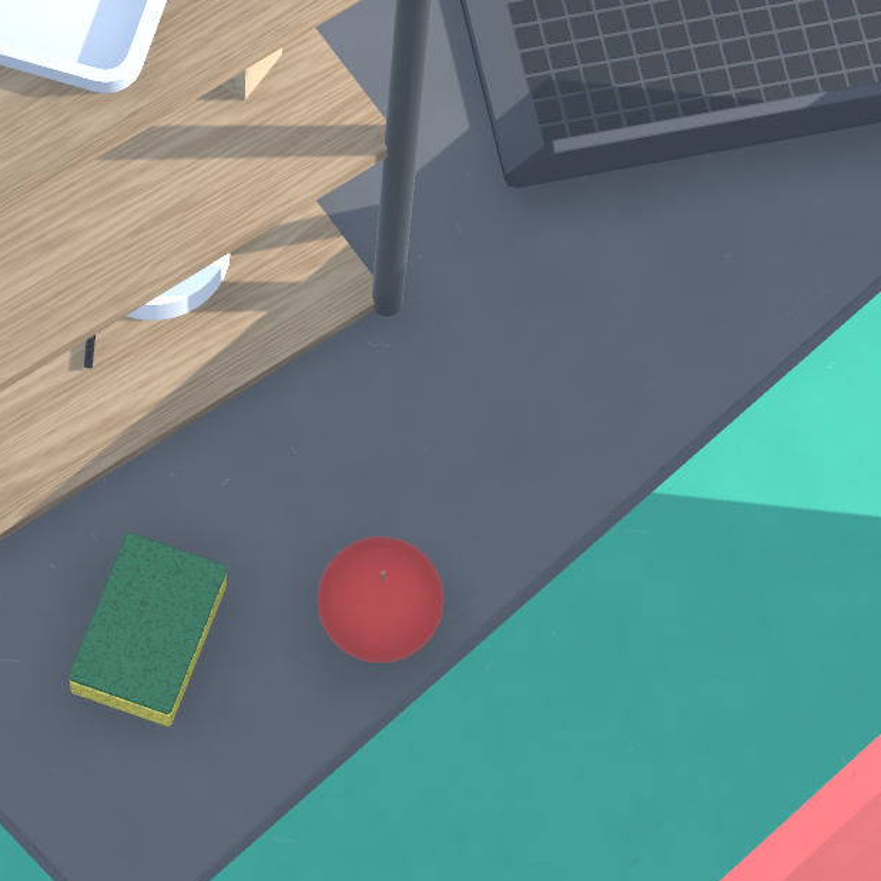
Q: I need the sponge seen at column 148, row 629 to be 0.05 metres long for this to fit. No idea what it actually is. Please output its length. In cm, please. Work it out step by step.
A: Depth ~ 250.8 cm
Edge pixels: (117, 707), (179, 550)
Apparent span = sqrt((179 - 117)**2 + (707 - 550)**2) = 169 px
Focal length ~ 3990 px
Real span = depth * apparent span / focal length = 250.8 * 169 / 3990 = 10.6 cm
